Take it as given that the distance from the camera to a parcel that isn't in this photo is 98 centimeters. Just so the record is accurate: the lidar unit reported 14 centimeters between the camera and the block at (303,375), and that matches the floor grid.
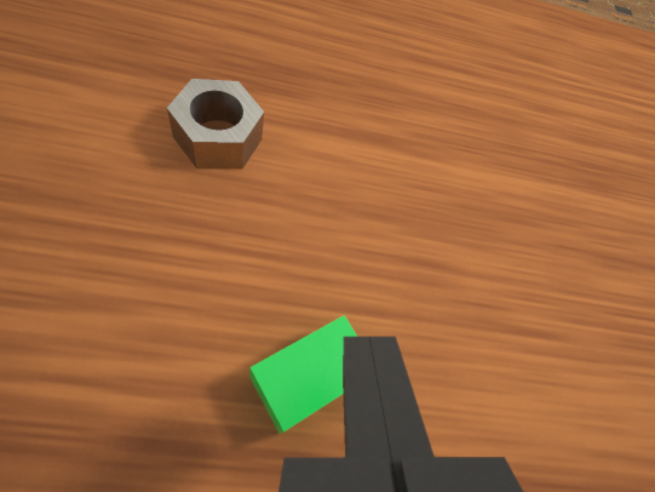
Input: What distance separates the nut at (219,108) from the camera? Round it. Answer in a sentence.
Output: The nut at (219,108) is at a depth of 20 centimeters.
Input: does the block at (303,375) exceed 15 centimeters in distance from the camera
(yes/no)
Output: No.
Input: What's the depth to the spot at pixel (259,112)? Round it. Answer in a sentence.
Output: The z-distance from the camera to the spot at pixel (259,112) is 19 centimeters.
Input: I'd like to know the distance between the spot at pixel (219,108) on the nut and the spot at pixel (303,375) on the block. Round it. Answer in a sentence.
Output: Measured in 3D, the distance from the spot at pixel (219,108) on the nut to the spot at pixel (303,375) on the block is 13 centimeters.
